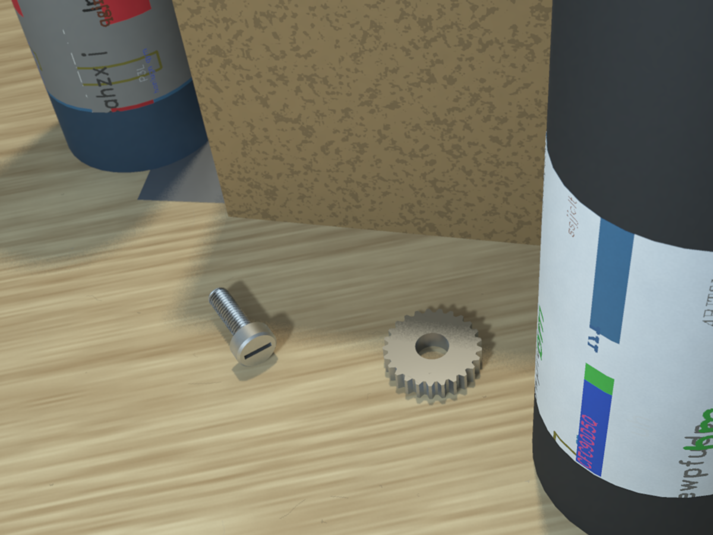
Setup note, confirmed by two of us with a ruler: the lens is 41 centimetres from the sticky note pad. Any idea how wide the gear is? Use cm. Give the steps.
Distance from the camera ~ 42.6 cm
Opposite edges: (384, 358), (481, 348)
Size in pixels = sqrt((481 - 384)**2 + (358 - 348)**2) = 98 px
Focal length ~ 1030 px
Actual size = distance from the camera * size in pixels / focal length = 42.6 * 98 / 1030 = 4.1 cm
